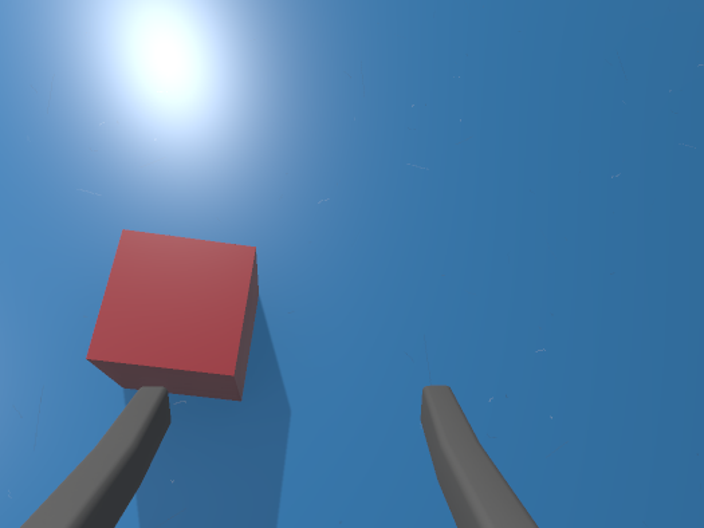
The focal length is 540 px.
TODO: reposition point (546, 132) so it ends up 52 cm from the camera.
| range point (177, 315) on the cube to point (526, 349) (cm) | 15.5 |
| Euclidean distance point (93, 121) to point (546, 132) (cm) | 23.7 |
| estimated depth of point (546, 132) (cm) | 30.2 |
